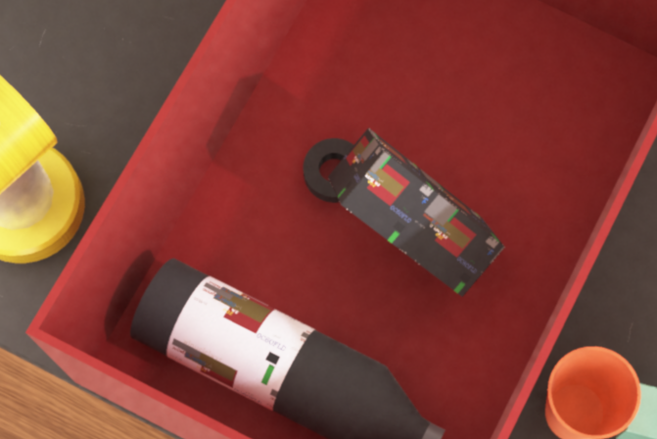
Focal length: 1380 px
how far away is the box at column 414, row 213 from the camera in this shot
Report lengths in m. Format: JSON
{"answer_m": 1.29}
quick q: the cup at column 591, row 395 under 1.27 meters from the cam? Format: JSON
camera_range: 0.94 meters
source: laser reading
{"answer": true}
